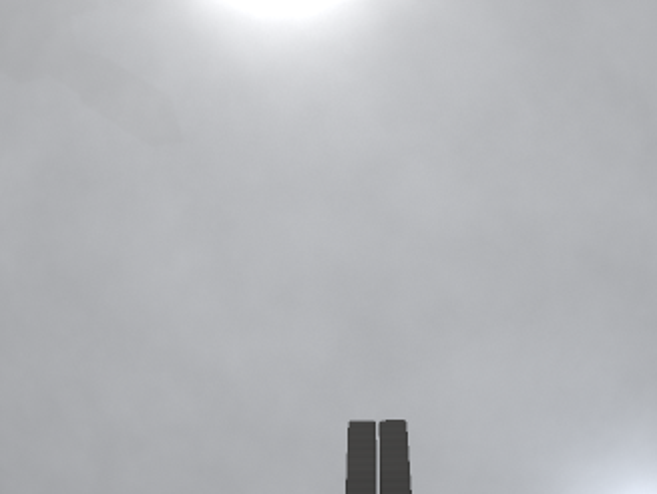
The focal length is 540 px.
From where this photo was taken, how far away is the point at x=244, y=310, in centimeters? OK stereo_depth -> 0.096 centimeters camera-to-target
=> About 21.6 centimeters, going by the photo. Is 0.096 centimeters a typo?
